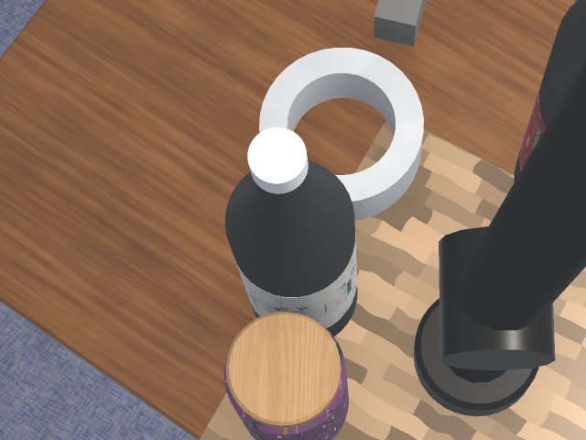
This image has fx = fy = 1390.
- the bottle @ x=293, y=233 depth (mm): 767
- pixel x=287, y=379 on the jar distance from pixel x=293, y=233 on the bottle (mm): 115
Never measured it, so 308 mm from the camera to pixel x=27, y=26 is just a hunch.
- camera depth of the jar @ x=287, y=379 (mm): 840
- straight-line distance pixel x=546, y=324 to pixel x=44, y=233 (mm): 402
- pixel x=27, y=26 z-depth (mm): 1062
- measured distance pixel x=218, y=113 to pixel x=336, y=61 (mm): 103
